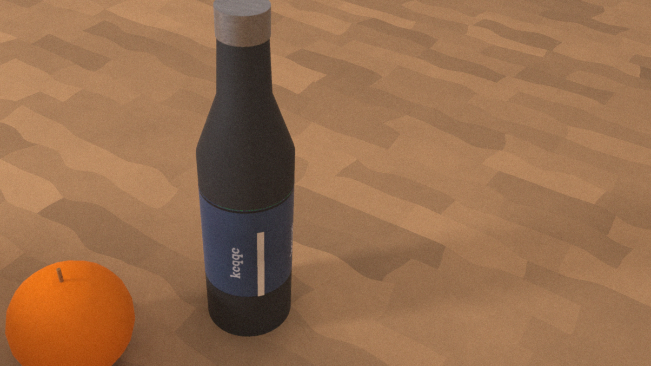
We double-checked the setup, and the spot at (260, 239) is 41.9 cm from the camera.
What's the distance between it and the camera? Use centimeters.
41.9 cm.

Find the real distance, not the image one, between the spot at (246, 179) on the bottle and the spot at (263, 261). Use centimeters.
6.8 cm.

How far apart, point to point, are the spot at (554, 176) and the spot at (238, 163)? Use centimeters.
36.9 cm.

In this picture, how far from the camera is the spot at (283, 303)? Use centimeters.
47.2 cm.

